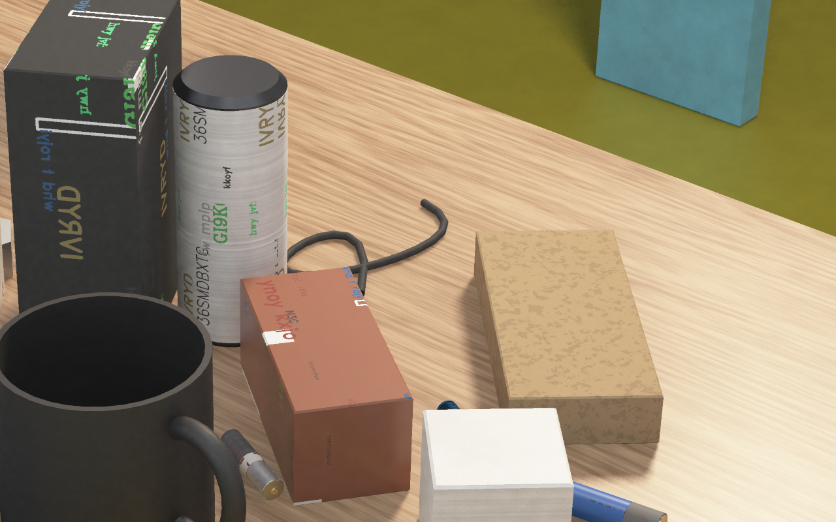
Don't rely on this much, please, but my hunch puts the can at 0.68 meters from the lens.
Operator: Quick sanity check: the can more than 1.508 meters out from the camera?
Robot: no
